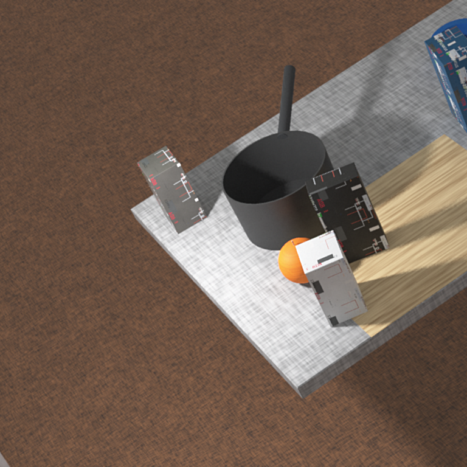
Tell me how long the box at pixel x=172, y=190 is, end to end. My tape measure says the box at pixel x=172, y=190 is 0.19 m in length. 0.19 m
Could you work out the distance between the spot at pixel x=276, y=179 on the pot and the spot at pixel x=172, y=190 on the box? 0.24 m
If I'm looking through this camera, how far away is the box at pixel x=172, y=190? 4.14 m
